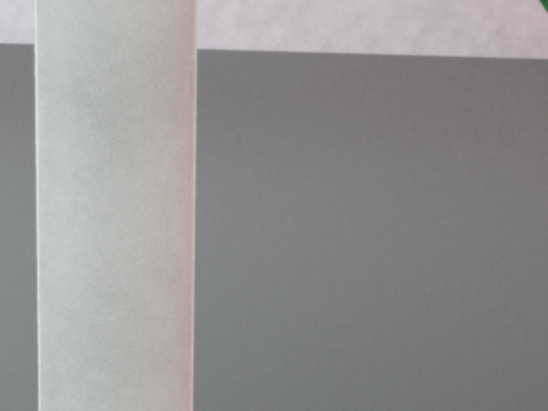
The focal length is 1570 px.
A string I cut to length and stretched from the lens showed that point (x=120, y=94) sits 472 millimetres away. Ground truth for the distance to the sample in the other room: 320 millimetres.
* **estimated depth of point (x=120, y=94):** 472 millimetres
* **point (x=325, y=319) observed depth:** 1589 millimetres
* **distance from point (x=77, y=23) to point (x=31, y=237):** 1451 millimetres
